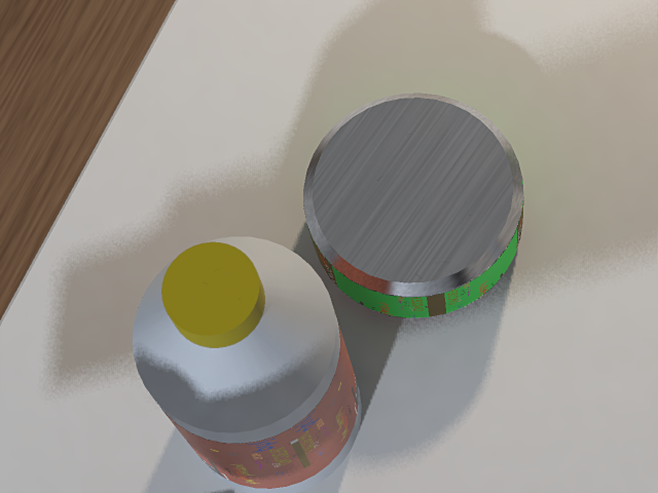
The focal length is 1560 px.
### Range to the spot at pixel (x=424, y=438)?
59.8 centimetres

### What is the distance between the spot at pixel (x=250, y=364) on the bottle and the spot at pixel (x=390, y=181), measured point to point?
13.7 centimetres

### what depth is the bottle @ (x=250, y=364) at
48.7 centimetres

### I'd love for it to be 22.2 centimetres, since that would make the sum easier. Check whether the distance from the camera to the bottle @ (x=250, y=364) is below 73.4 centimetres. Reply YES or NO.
YES

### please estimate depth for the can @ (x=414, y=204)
59.4 centimetres

